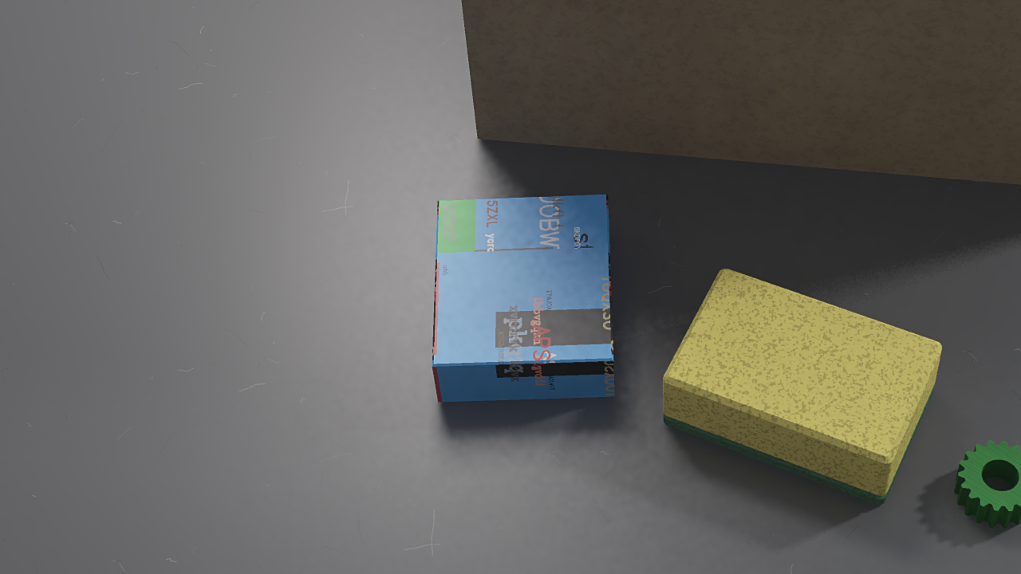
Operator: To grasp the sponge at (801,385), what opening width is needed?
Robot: 67 millimetres.
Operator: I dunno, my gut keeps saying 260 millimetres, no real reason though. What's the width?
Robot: 67 millimetres.
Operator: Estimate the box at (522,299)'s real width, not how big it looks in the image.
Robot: 72 millimetres.
